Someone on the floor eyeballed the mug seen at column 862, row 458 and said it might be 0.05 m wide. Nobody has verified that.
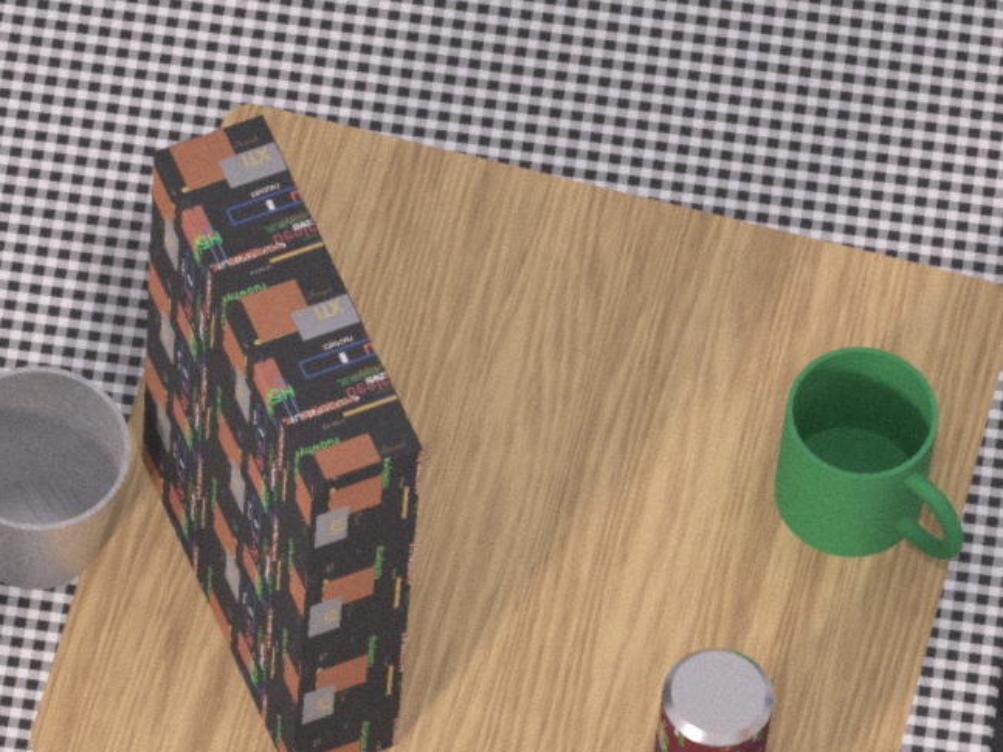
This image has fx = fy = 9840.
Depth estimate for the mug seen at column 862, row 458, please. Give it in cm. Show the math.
Physical size: about 7.4 cm
Edge pixels: (781, 450), (933, 453)
Size in the image = sqrt((933 - 781)^2 + (453 - 450)^2) = 152 px
Depth = focal length * physical size / size in the image = 9840 * 7.4 / 152 = 479.1 cm
